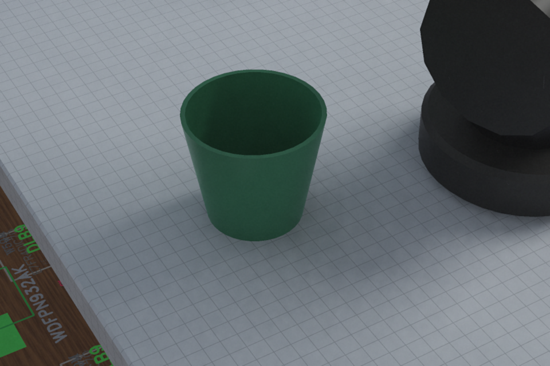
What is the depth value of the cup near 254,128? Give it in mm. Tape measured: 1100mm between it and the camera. 1100mm.
